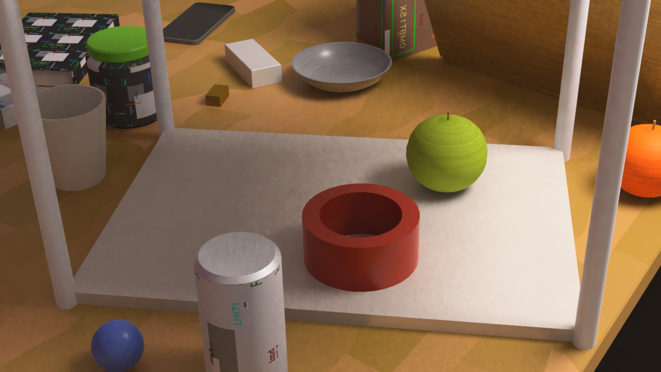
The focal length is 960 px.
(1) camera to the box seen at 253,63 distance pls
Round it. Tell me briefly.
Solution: It's about 125cm away.
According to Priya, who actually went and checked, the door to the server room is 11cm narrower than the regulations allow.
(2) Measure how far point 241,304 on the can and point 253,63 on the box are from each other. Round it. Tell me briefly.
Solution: Around 60cm.
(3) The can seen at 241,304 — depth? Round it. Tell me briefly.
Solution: The camera is 70cm from the can seen at 241,304.
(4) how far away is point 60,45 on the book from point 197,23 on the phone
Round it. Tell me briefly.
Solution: Roughly 21cm.
